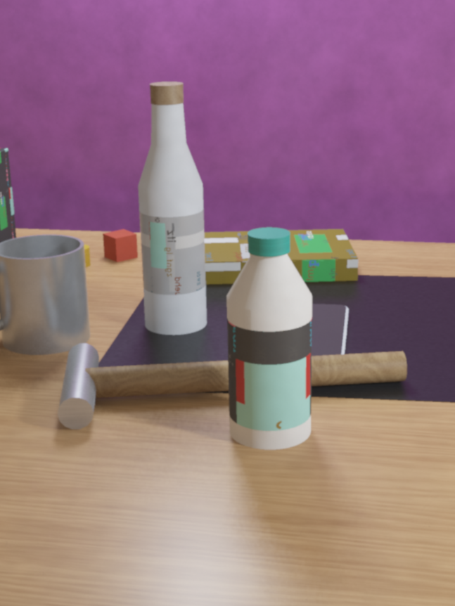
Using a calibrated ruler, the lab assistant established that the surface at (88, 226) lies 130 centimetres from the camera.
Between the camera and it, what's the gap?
130 centimetres
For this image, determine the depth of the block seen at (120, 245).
Approx. 100.6 centimetres
